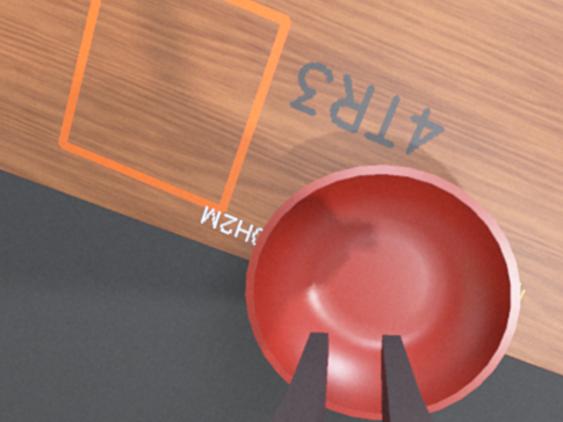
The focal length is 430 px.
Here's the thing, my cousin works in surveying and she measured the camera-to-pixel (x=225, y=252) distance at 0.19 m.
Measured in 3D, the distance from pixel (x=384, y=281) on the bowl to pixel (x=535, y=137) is 0.081 m.
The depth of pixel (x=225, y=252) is 0.19 m.
